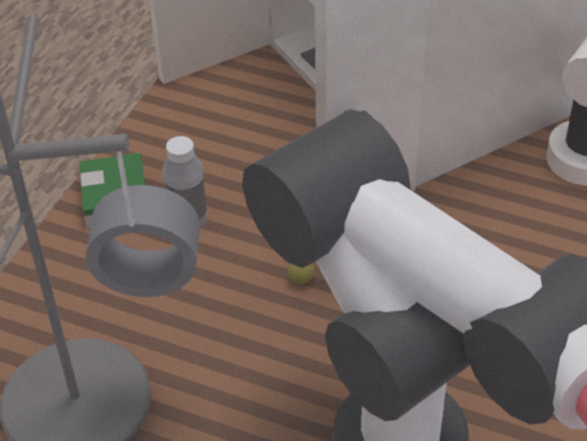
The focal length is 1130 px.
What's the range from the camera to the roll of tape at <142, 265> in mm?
The distance from the camera to the roll of tape at <142, 265> is 1064 mm.
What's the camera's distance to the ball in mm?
In camera coordinates, the ball has a depth of 1264 mm.
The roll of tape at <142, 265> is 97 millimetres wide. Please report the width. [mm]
The roll of tape at <142, 265> measures 97 mm across.
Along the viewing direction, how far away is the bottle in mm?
The distance between the lens and the bottle is 1306 mm.
